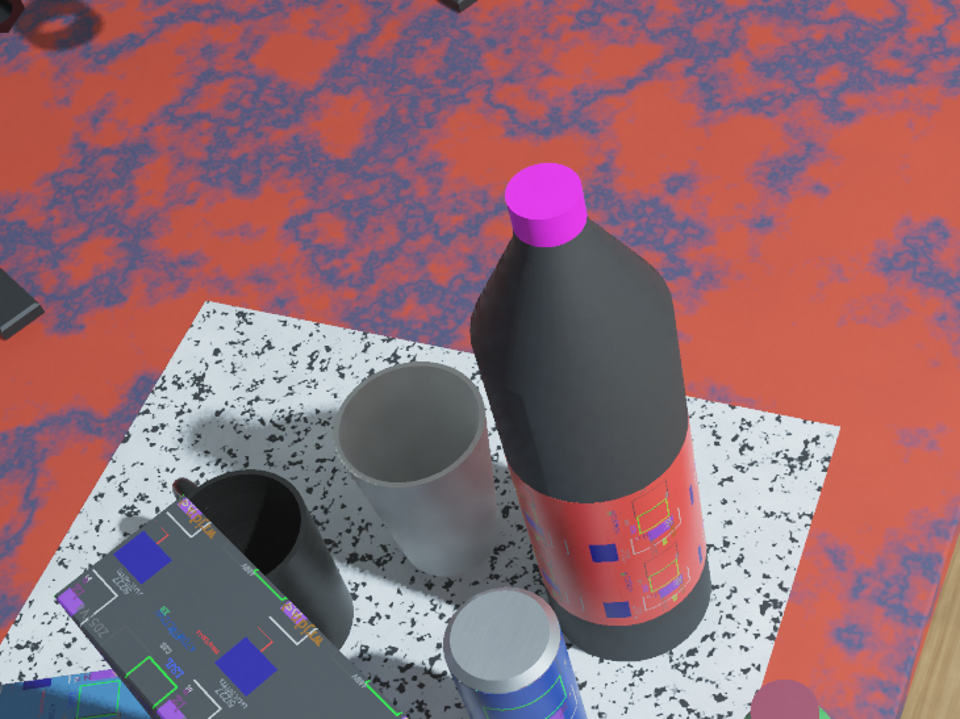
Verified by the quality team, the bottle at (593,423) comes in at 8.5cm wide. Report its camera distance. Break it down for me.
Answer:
Physical span ≈ 8.5 cm (given)
Endpoints: (499, 439), (683, 384)
Span in the image = √((683 - 499)² + (439 - 384)²) = 192 px
Focal length ≈ 1620 px
Depth = focal length × physical span / span in the image = 1620 × 8.5 / 192 = 71.7 cm
